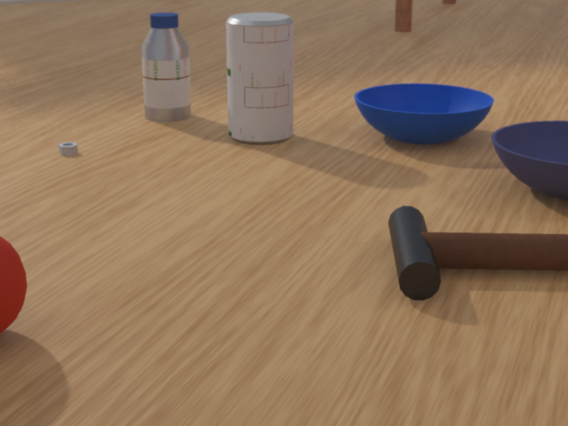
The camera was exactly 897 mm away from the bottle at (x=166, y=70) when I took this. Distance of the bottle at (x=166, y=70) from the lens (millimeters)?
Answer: 897 mm
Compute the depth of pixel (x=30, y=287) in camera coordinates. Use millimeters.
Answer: around 554 mm
